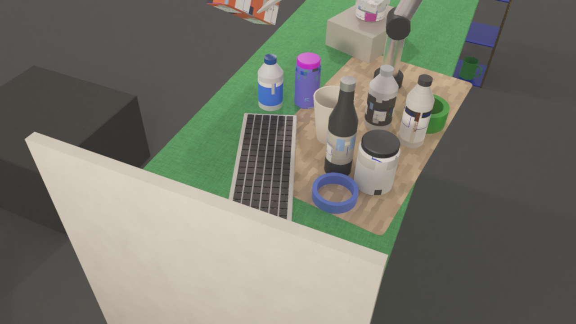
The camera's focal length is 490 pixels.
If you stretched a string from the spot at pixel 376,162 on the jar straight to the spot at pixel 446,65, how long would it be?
60.7 cm.
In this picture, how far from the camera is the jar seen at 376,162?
95.4 cm.
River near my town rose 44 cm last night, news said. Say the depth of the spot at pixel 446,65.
141.2 cm.
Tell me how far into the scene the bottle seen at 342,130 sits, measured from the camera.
96.9 cm.
